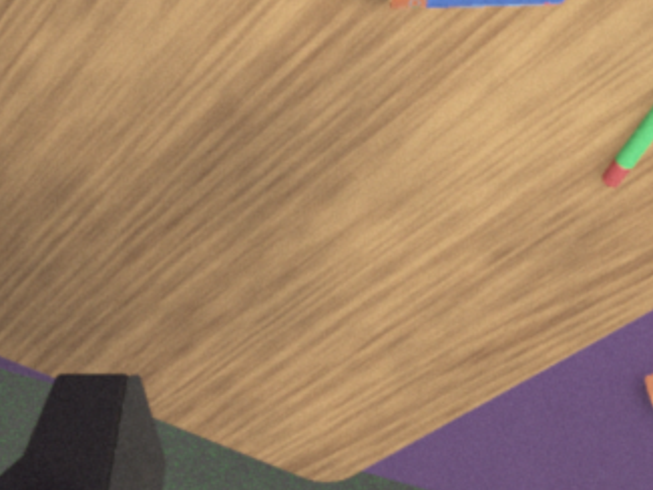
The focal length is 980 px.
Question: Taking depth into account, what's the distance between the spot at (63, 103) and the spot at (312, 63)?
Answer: Straight line: 88 mm.

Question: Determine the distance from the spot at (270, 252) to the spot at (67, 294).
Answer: It comes to 92 mm.

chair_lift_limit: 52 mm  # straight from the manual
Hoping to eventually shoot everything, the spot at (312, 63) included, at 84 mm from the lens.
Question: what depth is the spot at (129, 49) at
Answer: The depth is 321 mm.

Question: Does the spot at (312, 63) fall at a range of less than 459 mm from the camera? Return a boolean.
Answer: true

